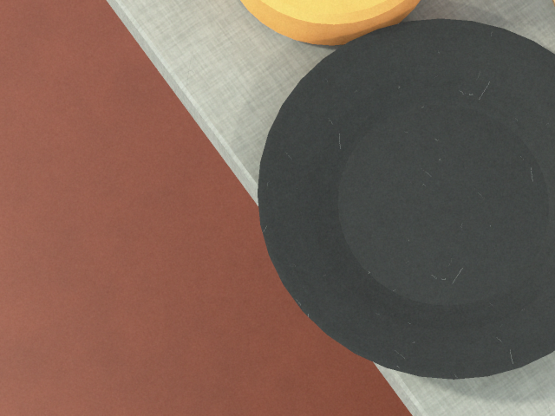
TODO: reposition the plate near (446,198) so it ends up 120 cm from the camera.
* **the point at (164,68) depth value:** 85.6 cm.
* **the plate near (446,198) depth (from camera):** 82.3 cm.
